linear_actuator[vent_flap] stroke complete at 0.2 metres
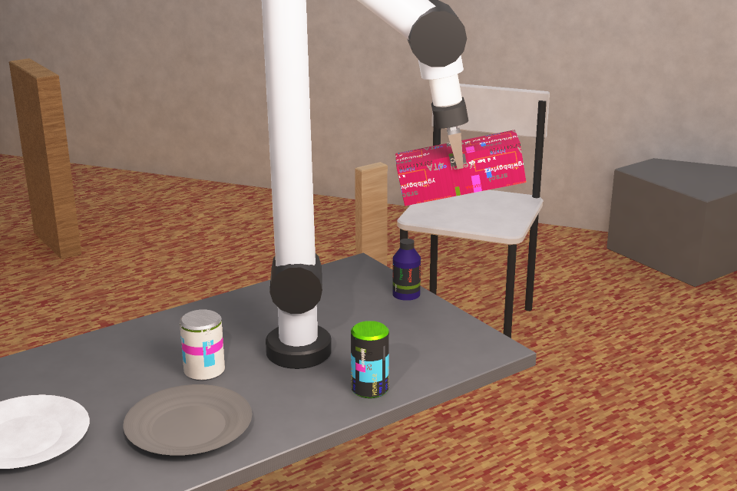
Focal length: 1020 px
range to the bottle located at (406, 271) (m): 2.09
